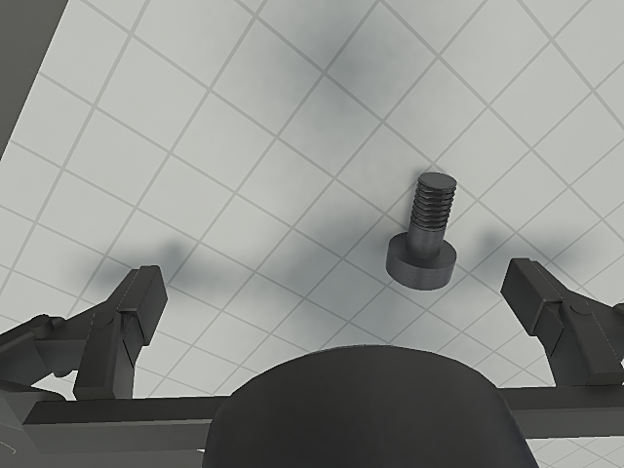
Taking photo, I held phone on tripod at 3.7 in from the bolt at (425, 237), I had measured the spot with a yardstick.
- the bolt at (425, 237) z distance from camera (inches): 3.7
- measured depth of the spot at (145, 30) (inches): 3
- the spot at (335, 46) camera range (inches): 3.2
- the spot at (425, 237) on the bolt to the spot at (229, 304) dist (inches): 2.3
